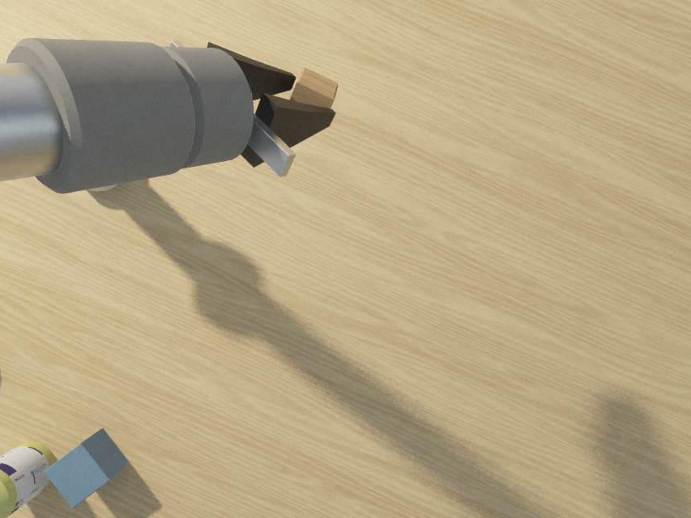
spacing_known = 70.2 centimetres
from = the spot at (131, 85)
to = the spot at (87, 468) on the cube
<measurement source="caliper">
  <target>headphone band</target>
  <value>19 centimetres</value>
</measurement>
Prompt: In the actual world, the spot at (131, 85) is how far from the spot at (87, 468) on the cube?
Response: As the crow flies, the spot at (87, 468) on the cube to the spot at (131, 85) is 70.2 centimetres.

